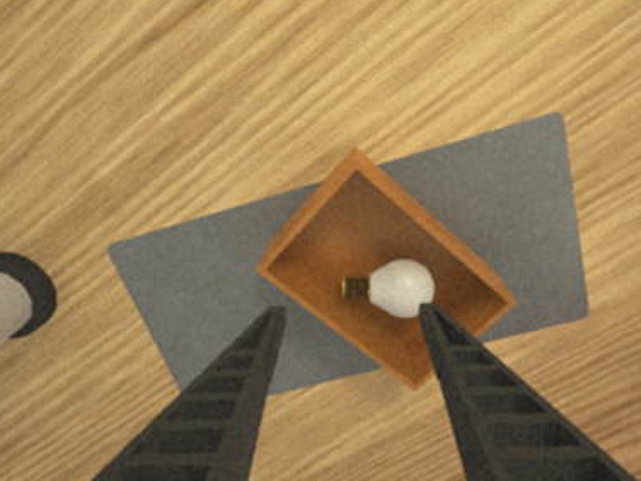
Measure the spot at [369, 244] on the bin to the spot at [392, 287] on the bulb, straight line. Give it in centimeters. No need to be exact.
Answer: 6cm
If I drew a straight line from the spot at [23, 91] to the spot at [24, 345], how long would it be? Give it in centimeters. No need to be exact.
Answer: 27cm
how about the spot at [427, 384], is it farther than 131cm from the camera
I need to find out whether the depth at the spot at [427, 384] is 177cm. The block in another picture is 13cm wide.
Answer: nope
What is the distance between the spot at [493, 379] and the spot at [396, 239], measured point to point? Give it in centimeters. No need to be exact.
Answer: 31cm
